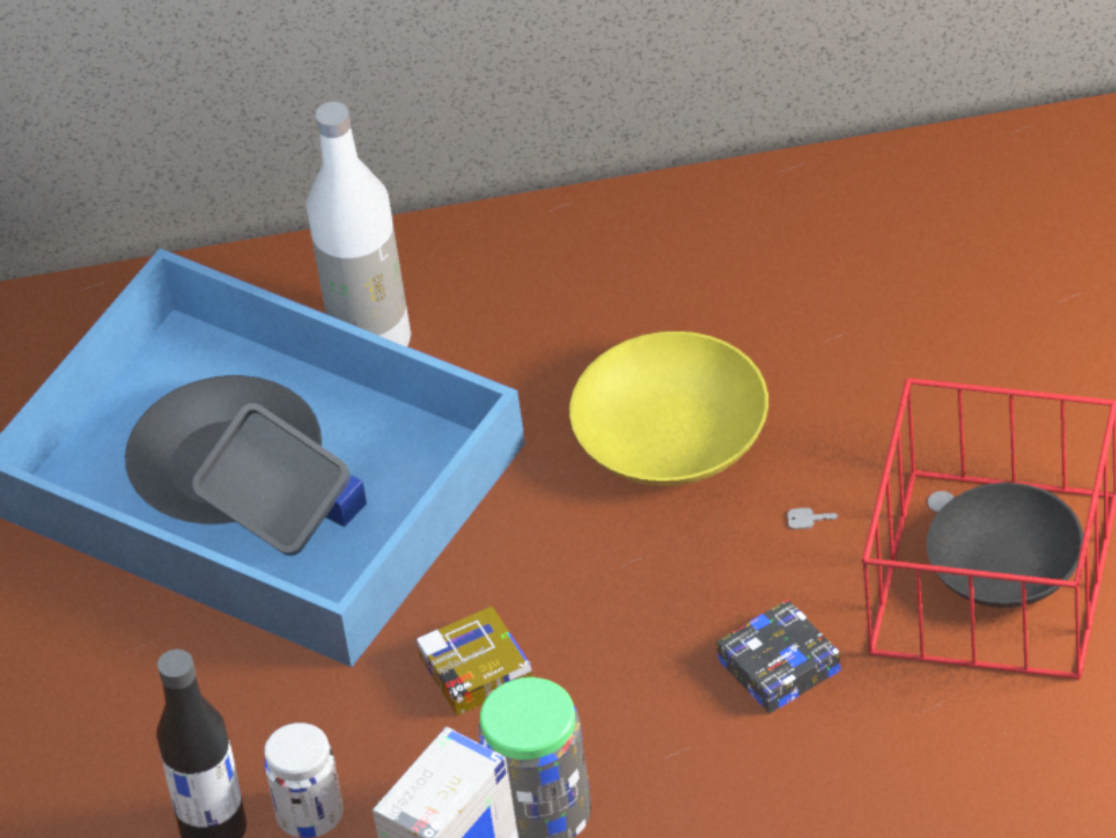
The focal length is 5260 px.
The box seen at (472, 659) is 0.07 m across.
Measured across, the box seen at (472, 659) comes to 0.07 m.
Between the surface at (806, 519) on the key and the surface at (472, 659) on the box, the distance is 0.3 m.
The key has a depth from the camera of 4.15 m.
